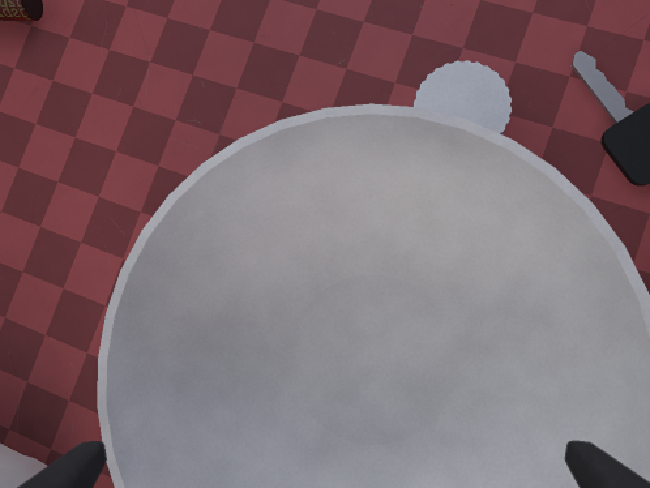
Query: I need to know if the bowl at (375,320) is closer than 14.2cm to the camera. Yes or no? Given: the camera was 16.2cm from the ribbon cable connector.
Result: No
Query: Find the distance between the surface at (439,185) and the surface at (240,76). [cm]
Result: About 10.2cm
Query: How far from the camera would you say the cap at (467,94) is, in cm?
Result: About 18.4cm
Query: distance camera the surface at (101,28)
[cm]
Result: About 23.3cm
